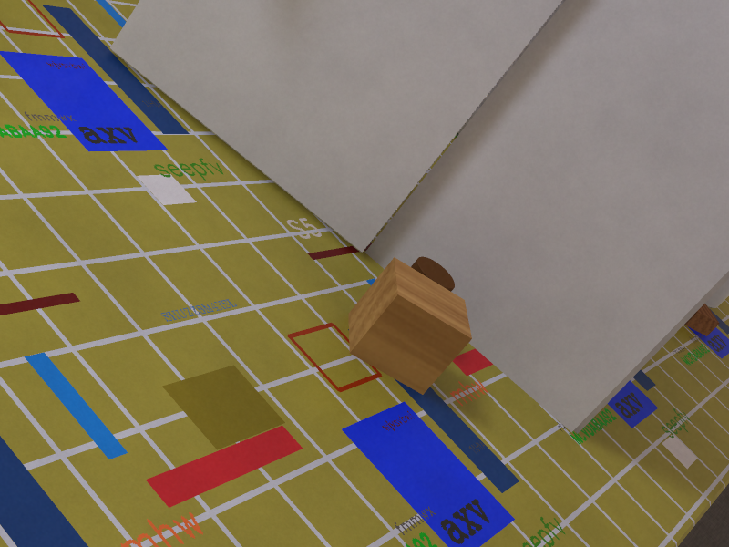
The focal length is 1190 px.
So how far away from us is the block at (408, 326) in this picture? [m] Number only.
0.581
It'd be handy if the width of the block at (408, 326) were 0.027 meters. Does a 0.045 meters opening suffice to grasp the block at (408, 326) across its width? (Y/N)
N
